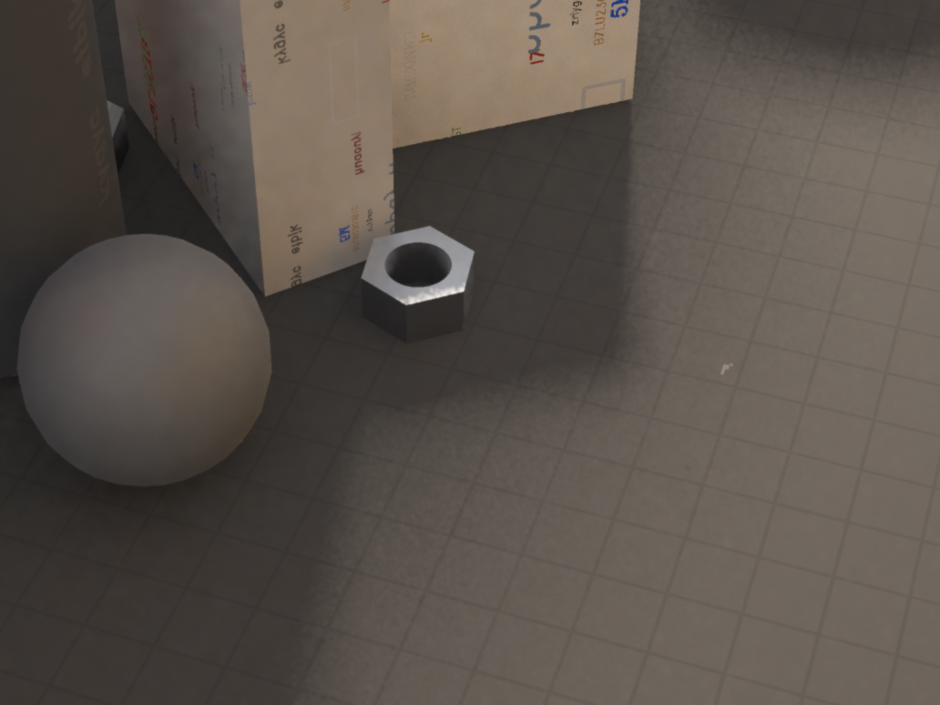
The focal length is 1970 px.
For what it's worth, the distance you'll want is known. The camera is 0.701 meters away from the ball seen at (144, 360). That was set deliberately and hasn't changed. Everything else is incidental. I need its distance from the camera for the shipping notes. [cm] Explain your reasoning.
Depth ~ 70.1 cm (your figure)
There's nothing to calculate: the depth is 70.1 cm.
